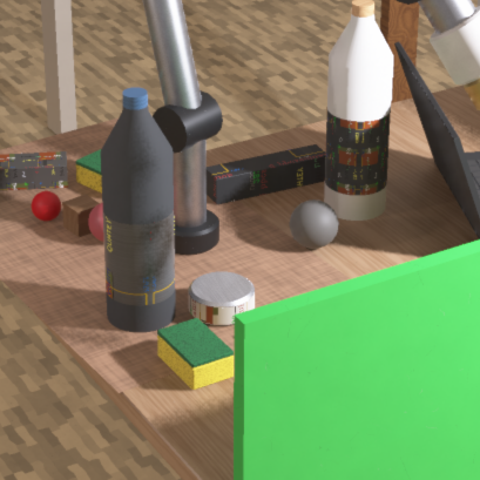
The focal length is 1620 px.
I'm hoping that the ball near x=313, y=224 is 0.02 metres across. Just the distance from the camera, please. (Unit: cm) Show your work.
Physical span ≈ 6.3 cm
Edge pixels: (290, 224), (337, 224)
Span in pixels = 337 − 290 = 47 px
Depth = focal length × physical span / span in pixels = 1620 × 6.3 / 47 = 217.1 cm
